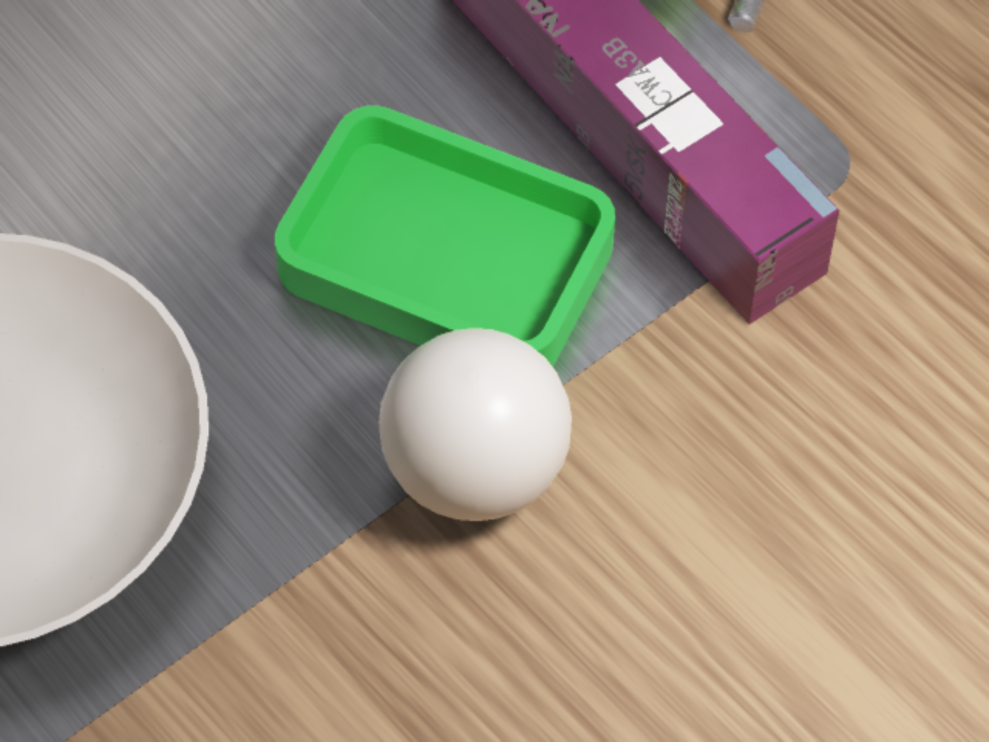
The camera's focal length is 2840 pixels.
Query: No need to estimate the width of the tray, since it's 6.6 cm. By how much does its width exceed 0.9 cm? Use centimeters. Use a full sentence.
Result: It works out to 5.7 cm.
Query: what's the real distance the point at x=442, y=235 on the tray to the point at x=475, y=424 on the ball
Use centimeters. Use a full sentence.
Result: In the real scene, the point at x=442, y=235 on the tray and the point at x=475, y=424 on the ball are separated by 10.6 cm, point to point.
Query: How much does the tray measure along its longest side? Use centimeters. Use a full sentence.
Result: Along its longest axis, the tray measures 9.3 cm.
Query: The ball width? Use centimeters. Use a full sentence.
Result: The true width of the ball is 5.4 cm.
